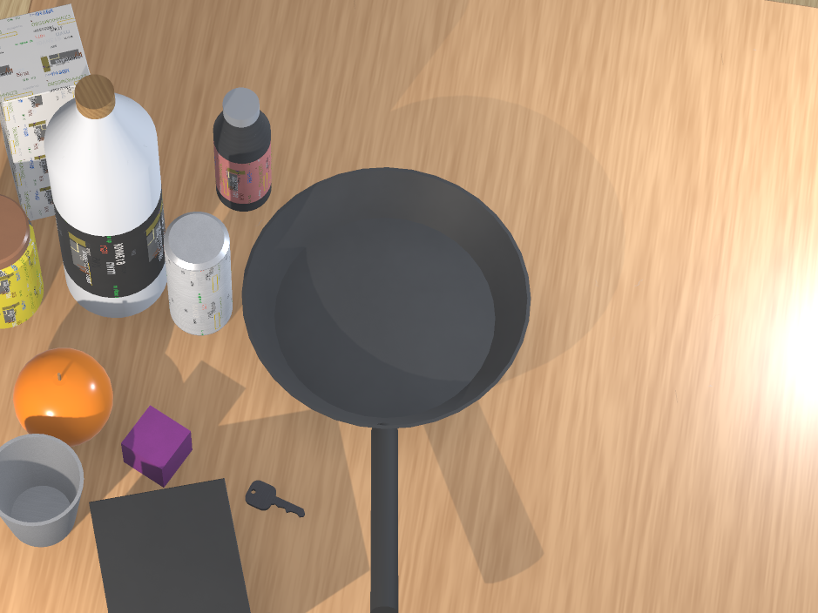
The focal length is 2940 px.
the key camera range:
2.4 metres
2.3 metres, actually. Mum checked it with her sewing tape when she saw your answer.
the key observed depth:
2.3 metres
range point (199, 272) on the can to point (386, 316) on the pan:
0.2 metres
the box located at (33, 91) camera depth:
2.2 metres
